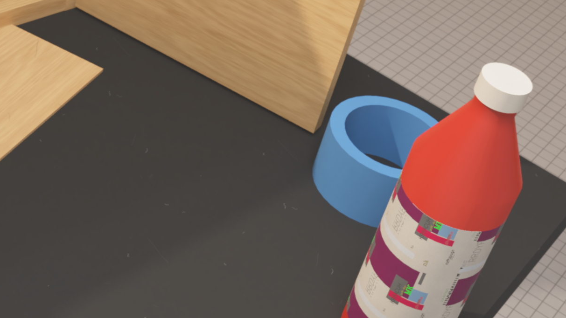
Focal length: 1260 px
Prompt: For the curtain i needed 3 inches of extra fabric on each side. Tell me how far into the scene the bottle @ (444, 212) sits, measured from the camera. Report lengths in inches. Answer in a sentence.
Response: The bottle @ (444, 212) sits 28.6 inches from the camera.

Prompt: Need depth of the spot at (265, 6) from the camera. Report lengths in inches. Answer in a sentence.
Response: The camera is separated from the spot at (265, 6) by 37.3 inches.

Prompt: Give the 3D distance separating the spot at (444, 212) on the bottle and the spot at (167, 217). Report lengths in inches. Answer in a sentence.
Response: A straight line from the spot at (444, 212) on the bottle to the spot at (167, 217) would be 8.8 inches long.

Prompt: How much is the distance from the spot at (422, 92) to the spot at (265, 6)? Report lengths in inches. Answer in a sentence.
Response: From the spot at (422, 92) to the spot at (265, 6) it is 73.9 inches.

